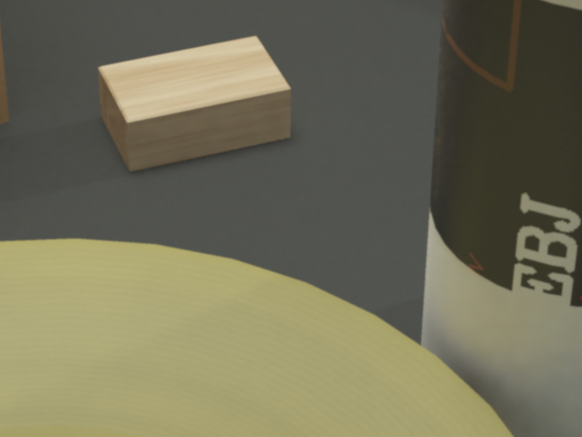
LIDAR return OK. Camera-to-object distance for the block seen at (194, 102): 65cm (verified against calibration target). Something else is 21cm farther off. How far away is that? 86cm.
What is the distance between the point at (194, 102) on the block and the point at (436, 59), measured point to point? Roughly 10.4cm.
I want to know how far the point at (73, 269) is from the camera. Roughly 58.2cm.
